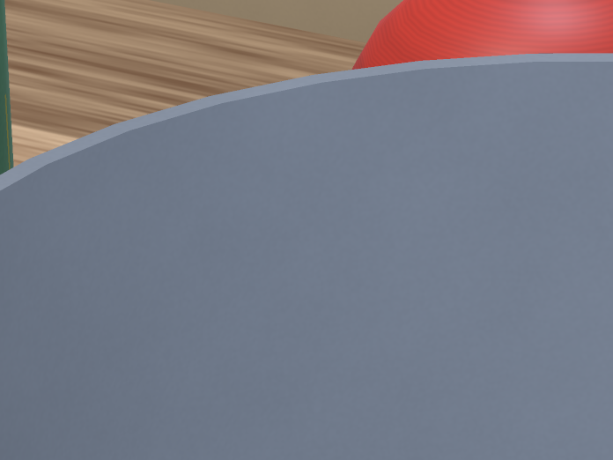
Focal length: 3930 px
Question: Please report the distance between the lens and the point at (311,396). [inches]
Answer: about 20.6 inches

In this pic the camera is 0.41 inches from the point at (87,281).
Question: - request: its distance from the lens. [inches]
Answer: About 19.4 inches, going by the photo. Is 0.41 inches a typo?

